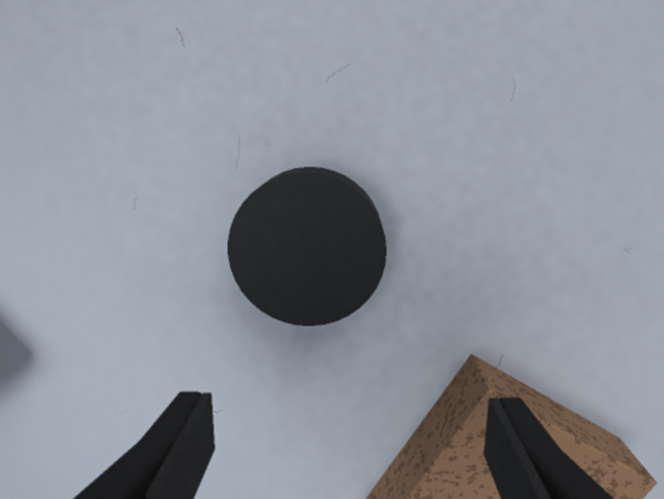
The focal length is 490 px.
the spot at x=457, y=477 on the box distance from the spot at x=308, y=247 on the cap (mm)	99
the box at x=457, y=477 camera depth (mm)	173
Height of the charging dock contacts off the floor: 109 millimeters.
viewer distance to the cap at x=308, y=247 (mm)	161
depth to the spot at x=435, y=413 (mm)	190
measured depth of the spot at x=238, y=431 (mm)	203
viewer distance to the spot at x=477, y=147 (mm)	170
